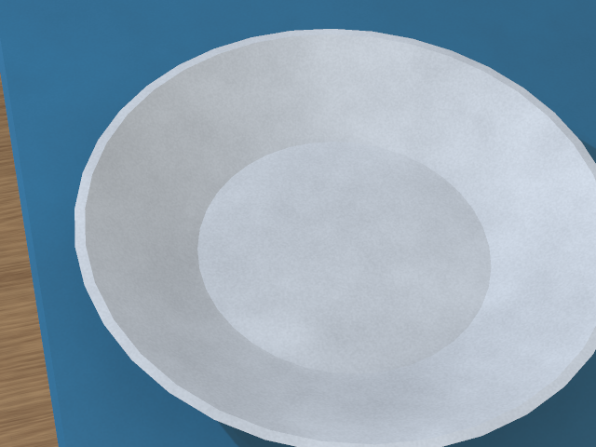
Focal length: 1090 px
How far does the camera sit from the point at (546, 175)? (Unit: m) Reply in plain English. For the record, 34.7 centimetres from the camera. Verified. The camera sees the point at (546, 175) at a depth of 0.347 m.
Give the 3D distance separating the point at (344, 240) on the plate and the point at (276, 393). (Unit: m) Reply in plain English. The segment joining the point at (344, 240) on the plate and the point at (276, 393) has a length of 0.065 m.
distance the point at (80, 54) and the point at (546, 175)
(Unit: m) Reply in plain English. The 3D distance between the point at (80, 54) and the point at (546, 175) comes to 0.172 m.
